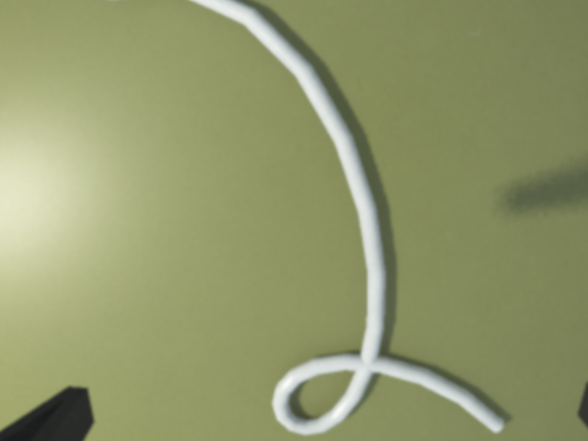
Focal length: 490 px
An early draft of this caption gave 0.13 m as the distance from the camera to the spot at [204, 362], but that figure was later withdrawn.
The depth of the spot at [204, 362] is 0.18 m.
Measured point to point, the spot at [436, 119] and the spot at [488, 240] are 0.047 m apart.
